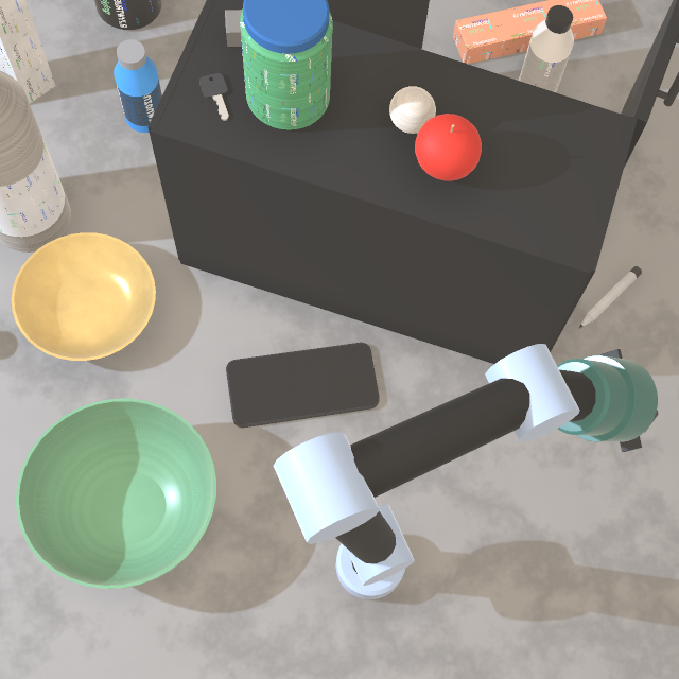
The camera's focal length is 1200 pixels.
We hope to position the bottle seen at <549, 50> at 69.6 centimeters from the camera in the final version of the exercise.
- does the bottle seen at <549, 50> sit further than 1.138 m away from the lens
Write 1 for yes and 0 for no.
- 1
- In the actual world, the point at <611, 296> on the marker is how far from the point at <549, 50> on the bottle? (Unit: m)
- About 0.298 m.
